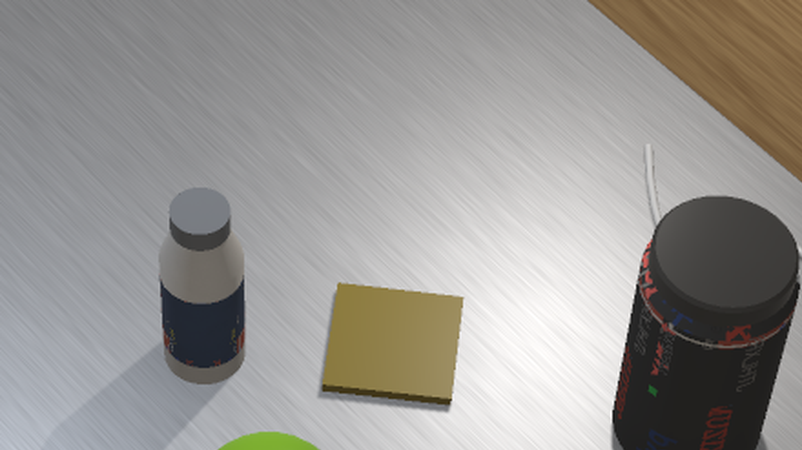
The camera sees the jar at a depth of 1.24 metres.
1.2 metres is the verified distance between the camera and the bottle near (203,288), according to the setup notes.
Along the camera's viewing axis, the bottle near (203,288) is 1.2 metres out.
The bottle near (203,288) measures 0.04 metres across.
